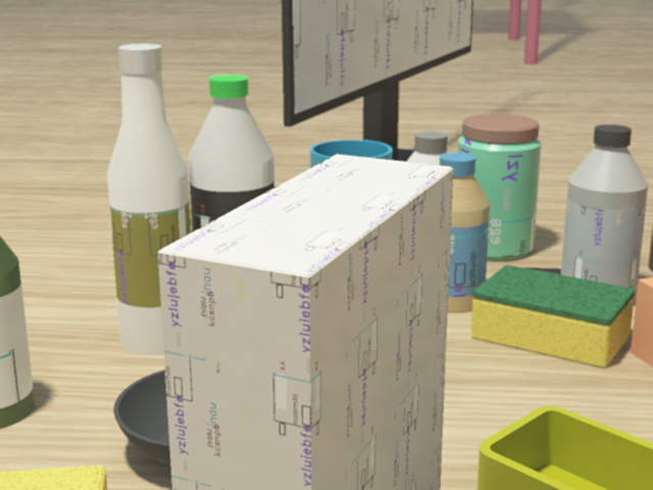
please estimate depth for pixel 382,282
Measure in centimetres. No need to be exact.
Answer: 39 cm
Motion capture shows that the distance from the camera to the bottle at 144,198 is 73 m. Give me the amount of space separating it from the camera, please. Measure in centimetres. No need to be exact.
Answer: About 73 cm, going by the photo. Is 73 m a typo?
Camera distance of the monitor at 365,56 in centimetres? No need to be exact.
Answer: 112 cm
